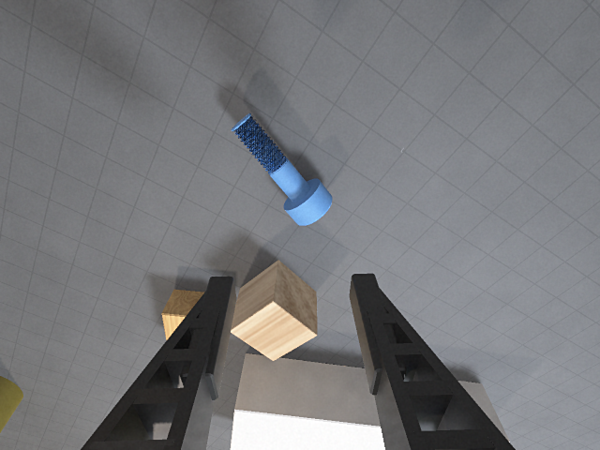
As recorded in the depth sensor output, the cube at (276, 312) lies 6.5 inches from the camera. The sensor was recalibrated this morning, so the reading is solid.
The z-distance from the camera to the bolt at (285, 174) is 5.7 inches.
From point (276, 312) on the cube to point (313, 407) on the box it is 3.5 inches.
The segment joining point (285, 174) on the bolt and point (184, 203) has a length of 2.5 inches.
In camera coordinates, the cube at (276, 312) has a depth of 6.5 inches.
